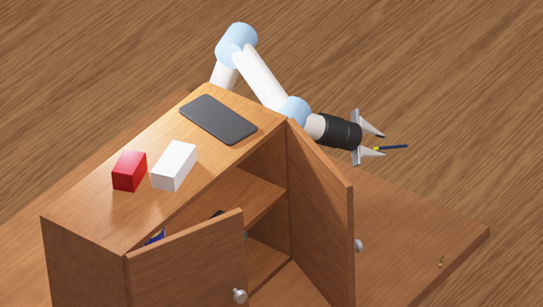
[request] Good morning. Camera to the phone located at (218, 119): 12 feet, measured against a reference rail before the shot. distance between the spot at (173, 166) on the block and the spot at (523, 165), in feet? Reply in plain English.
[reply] Straight-line distance, the spot at (173, 166) on the block to the spot at (523, 165): 5.6 feet.
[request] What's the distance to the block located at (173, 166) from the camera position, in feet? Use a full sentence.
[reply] The camera is separated from the block located at (173, 166) by 11.6 feet.
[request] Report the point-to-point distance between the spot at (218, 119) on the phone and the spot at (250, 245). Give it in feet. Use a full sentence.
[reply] The spot at (218, 119) on the phone and the spot at (250, 245) are 1 foot apart.
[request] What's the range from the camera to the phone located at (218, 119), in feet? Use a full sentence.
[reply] The camera is separated from the phone located at (218, 119) by 12 feet.
